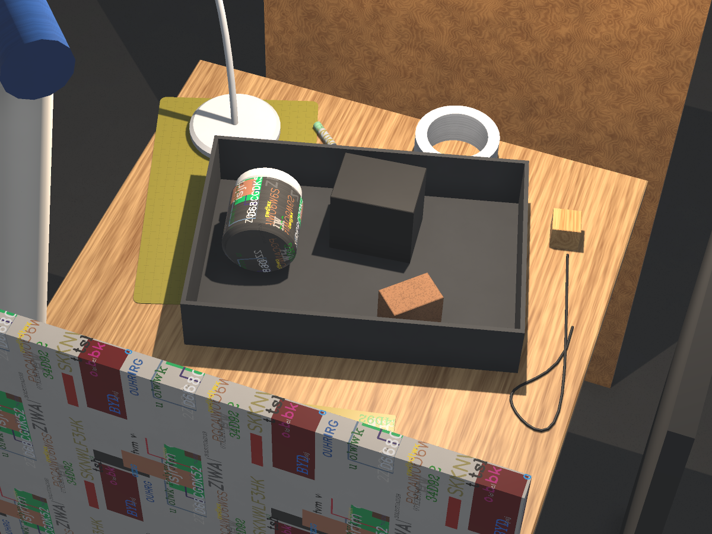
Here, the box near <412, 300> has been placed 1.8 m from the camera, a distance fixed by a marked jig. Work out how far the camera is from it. 1.8 m
